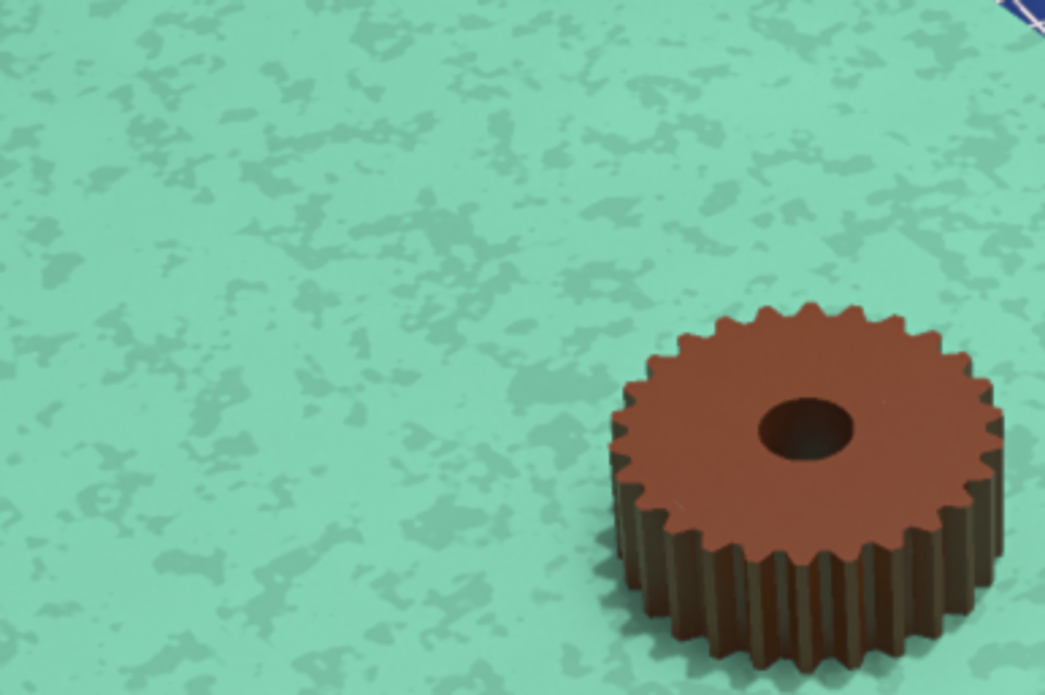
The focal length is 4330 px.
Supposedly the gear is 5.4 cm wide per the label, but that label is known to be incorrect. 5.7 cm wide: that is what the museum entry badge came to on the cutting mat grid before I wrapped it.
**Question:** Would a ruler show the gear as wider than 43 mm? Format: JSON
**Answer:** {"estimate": true}

